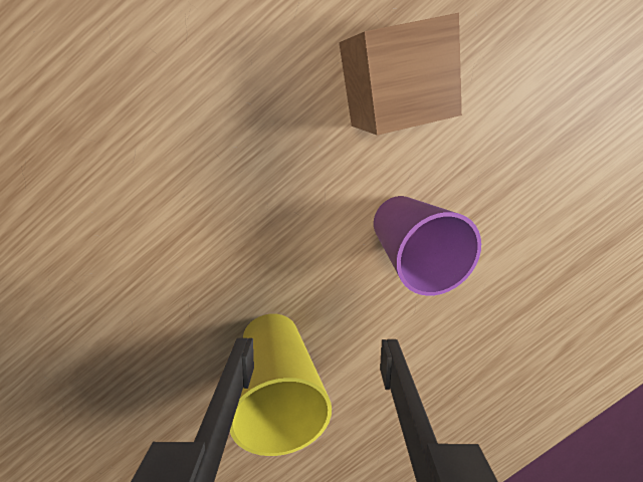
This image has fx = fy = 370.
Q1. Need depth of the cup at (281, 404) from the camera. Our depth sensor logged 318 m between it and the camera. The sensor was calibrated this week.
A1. I think there's been a mix-up: it looks like 318 mm, not 318 m.

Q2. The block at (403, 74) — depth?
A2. About 231 mm.

